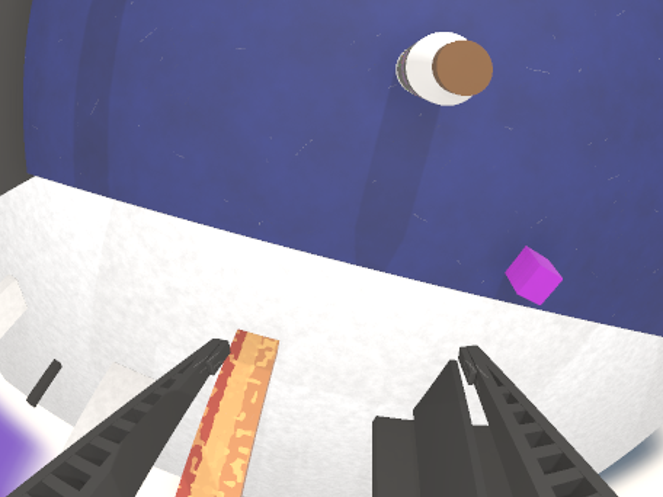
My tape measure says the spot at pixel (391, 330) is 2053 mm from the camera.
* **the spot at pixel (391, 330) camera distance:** 2053 mm
